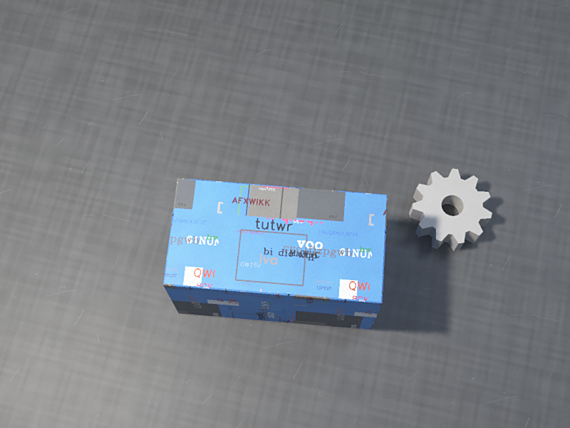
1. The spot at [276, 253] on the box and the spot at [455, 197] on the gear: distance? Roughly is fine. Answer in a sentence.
It comes to 15 cm.
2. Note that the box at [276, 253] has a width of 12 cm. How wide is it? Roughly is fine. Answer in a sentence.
The answer is 12 cm.
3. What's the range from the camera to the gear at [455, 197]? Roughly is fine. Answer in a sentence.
It's 57 cm away.
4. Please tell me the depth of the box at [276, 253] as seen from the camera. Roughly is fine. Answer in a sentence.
That's 49 cm.
